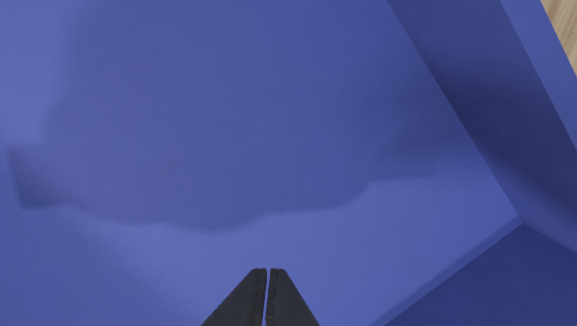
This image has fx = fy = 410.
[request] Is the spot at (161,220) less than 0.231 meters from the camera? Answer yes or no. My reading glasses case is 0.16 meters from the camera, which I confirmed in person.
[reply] yes
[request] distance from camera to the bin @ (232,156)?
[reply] ~0.15 meters
